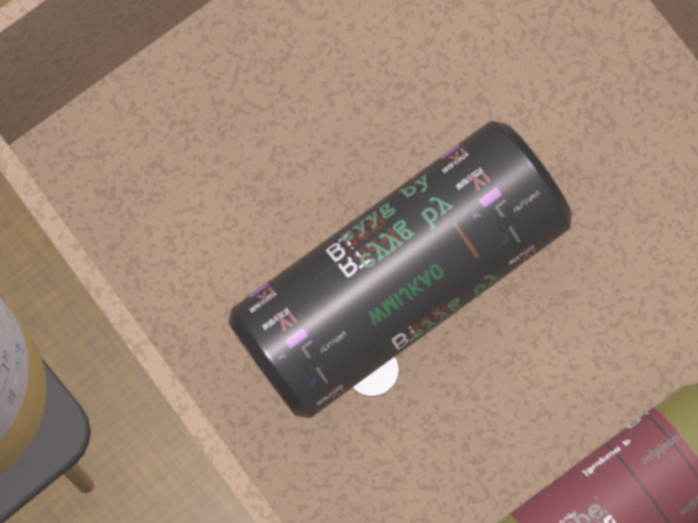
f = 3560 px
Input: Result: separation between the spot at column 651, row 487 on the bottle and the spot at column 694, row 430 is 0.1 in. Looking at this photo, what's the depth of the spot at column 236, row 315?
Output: 4.5ft.
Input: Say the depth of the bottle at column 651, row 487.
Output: 4.4ft.
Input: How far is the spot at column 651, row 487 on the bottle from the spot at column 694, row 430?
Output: Roughly 0.1ft. The 0.1 in figure must have the wrong number or unit.
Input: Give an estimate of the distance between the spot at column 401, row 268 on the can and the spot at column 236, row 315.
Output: 0.2ft.
